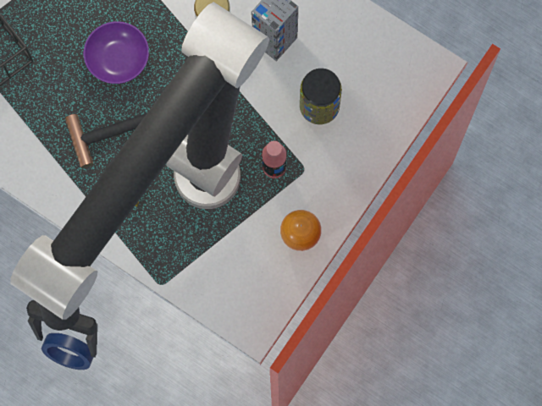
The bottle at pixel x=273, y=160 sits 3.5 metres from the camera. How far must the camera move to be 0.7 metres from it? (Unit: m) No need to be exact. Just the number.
2.8
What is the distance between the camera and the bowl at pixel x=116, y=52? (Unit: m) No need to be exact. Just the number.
3.7
